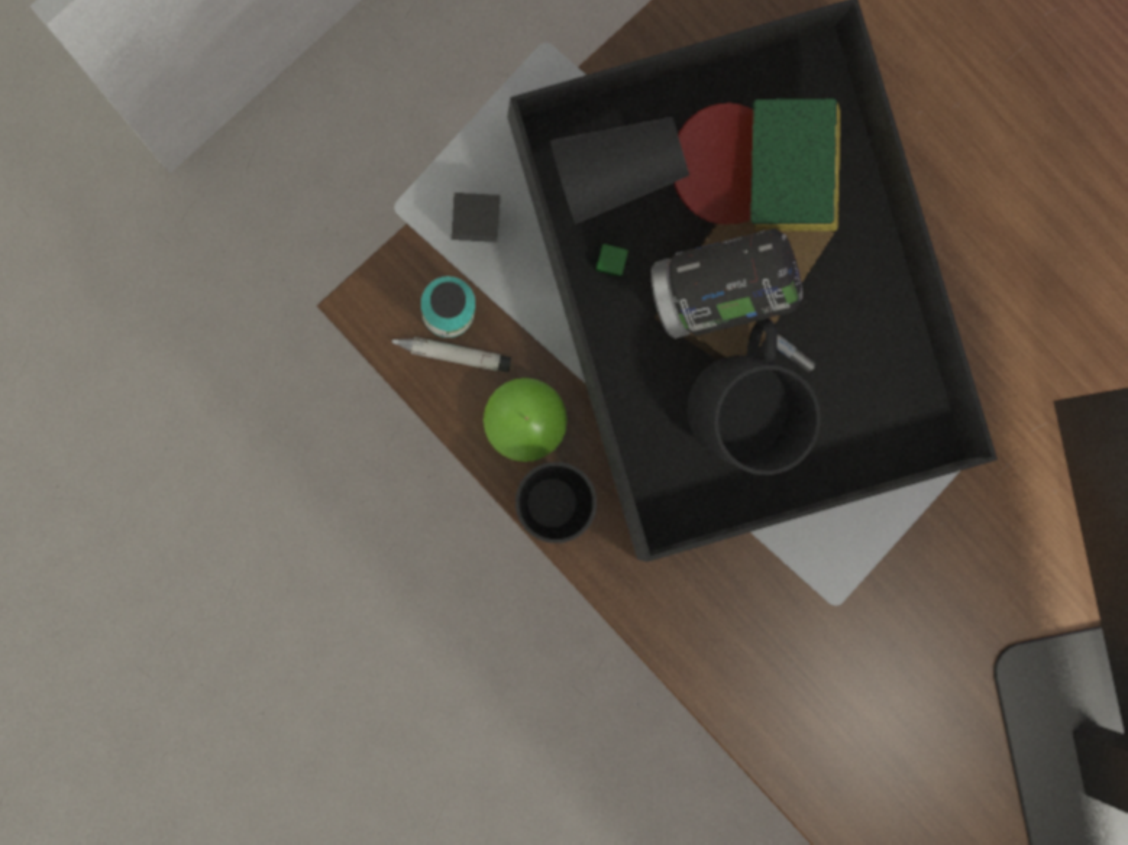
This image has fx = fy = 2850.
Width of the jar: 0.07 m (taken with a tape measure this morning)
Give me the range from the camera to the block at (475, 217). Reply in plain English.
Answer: 2.51 m from the camera.
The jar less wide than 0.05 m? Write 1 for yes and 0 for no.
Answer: 0
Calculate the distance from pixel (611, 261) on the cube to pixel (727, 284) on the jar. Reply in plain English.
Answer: 0.16 m
